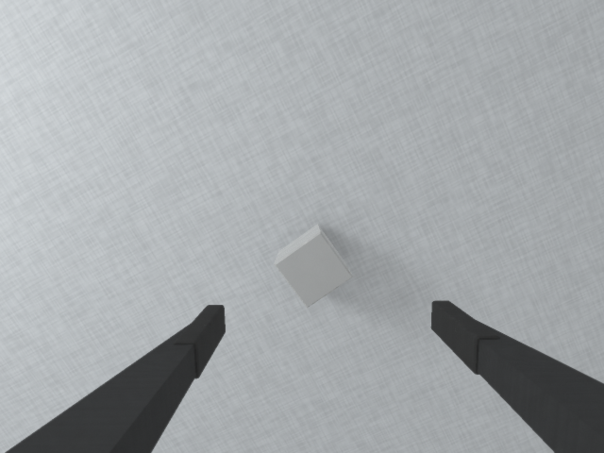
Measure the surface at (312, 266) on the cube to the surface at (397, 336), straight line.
It's about 4.9 inches.
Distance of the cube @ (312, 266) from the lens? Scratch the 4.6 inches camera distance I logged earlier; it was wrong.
That's 7.8 inches.
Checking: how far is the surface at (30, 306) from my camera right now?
Around 9.9 inches.
